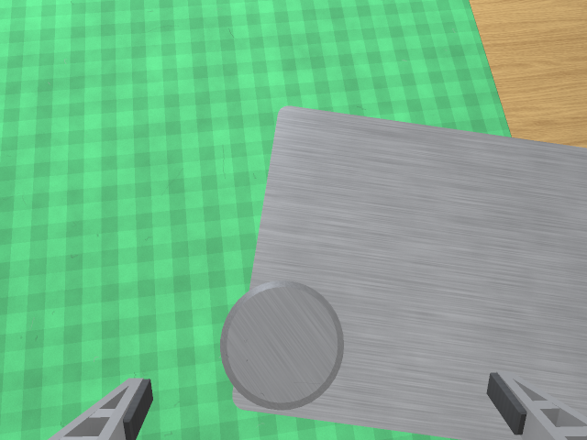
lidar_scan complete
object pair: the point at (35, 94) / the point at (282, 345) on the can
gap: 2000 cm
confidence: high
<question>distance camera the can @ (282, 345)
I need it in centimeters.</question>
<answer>20.7 cm</answer>
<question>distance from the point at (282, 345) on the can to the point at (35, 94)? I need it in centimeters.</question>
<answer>About 34.6 cm, going by the photo. Is 2000 cm a typo?</answer>
